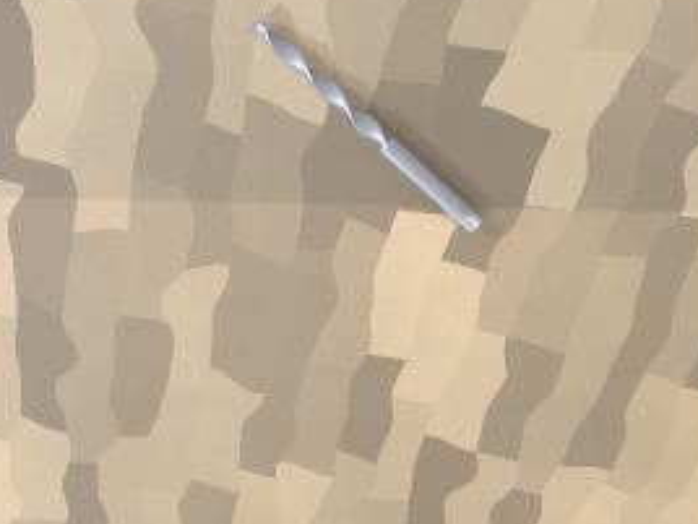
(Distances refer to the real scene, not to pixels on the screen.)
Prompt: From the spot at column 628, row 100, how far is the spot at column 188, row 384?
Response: Approximately 101mm.

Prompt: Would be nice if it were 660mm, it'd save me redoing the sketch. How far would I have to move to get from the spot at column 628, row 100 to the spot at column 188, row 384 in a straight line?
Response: Approximately 101mm.

